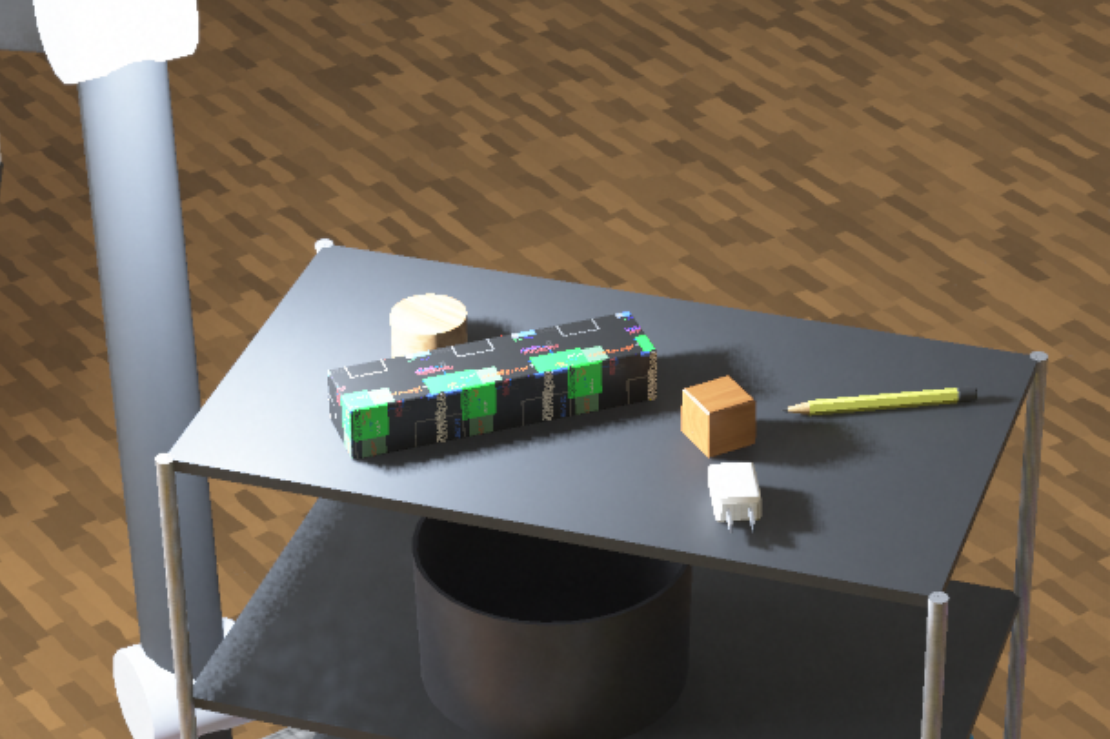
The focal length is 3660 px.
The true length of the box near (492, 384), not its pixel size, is 0.2 meters.
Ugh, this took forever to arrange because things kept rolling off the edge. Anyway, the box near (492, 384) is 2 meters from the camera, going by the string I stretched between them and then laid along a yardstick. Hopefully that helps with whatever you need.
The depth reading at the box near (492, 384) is 2 meters.
